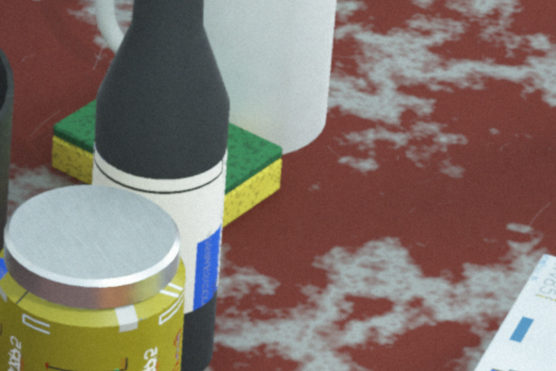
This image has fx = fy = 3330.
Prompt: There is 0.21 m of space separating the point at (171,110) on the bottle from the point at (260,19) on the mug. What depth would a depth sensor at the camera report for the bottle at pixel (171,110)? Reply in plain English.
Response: The distance from the camera to the bottle at pixel (171,110) is 1.47 m.

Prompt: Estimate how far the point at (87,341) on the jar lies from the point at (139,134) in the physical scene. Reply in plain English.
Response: From the point at (87,341) on the jar to the point at (139,134) it is 0.13 m.

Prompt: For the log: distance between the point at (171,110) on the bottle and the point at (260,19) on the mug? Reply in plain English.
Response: In the real scene, the point at (171,110) on the bottle and the point at (260,19) on the mug are separated by 0.21 m, point to point.

